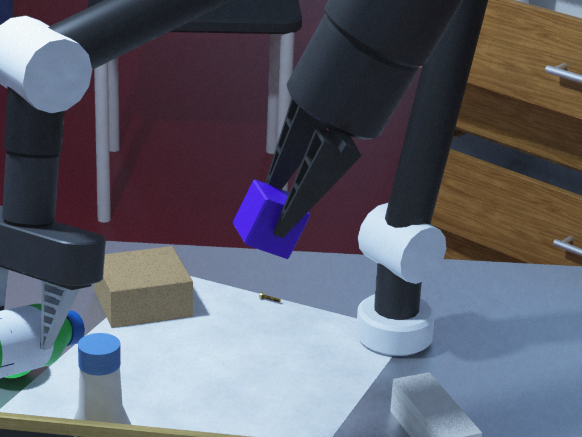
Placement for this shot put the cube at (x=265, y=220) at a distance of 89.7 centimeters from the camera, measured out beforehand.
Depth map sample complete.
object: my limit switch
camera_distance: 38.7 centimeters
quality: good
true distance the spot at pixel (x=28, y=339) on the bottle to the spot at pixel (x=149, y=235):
184 centimeters.
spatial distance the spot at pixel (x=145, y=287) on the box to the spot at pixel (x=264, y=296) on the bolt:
14.2 centimeters.
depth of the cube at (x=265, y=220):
89.7 centimeters.
